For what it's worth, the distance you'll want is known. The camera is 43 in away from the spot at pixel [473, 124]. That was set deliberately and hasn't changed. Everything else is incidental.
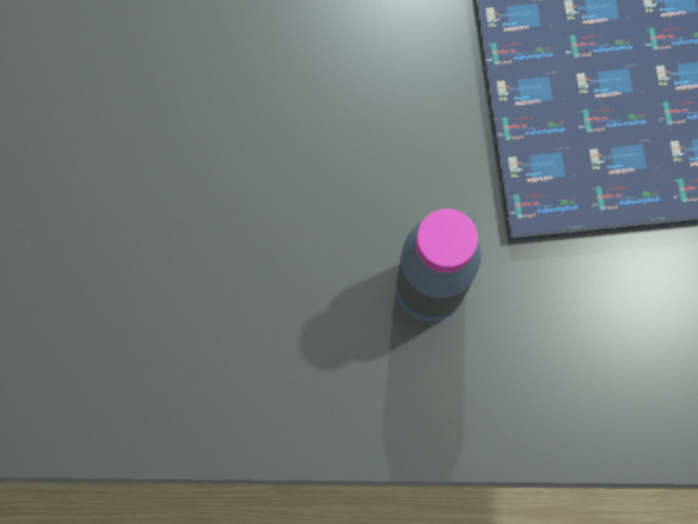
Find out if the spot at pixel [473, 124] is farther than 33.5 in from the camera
Yes
